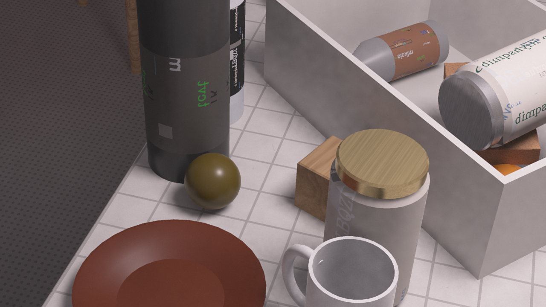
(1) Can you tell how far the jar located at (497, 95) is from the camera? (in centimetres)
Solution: around 77 cm
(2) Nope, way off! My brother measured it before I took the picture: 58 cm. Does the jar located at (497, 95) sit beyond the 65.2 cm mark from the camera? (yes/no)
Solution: no
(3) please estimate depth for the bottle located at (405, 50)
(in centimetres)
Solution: around 76 cm
